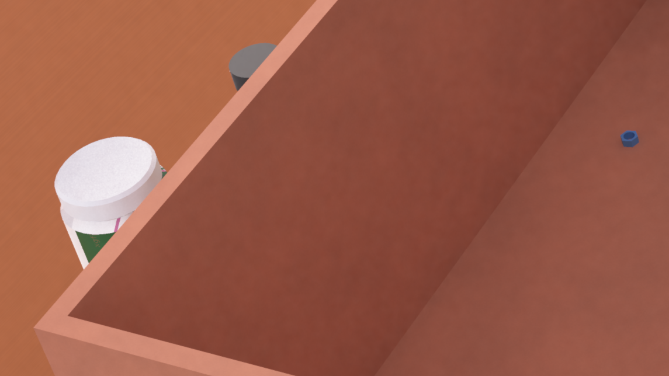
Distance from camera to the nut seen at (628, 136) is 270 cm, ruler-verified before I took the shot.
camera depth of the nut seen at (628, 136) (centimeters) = 270
